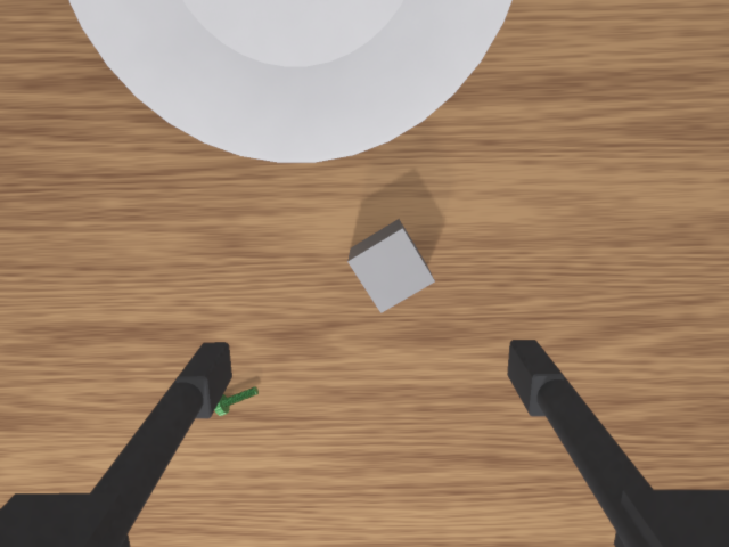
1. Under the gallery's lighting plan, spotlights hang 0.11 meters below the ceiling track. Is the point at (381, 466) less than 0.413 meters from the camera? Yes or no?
Yes.
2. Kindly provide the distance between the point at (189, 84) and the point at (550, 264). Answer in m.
approx 0.243 meters
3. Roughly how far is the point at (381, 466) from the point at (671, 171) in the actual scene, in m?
Just about 0.273 meters.
